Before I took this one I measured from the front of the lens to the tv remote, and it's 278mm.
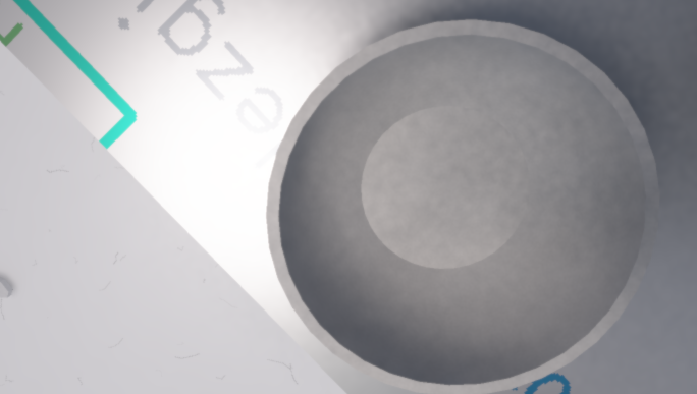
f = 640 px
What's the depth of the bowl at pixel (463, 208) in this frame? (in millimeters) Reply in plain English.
Somewhere near 177mm.

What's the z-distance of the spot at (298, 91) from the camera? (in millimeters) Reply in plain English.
I'd say 175mm.

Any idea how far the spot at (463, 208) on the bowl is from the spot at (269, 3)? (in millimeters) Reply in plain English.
roughly 76mm

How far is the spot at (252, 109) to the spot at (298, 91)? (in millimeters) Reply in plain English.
approx 14mm

